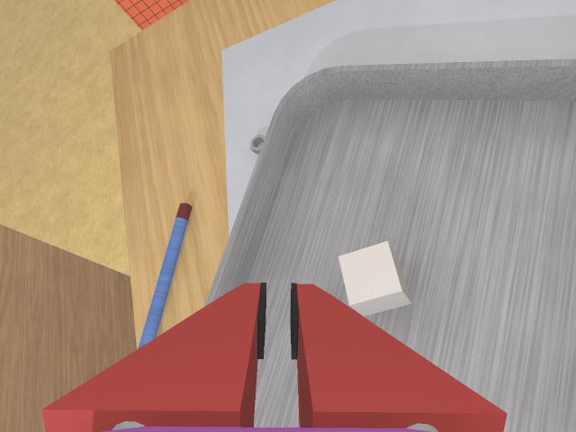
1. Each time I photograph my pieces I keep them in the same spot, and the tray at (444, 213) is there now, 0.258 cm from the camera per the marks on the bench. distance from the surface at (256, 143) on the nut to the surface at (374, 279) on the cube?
about 0.152 metres
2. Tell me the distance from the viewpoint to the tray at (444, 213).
It looks closer to 0.258 metres, so I'd double-check that 0.258 cm.
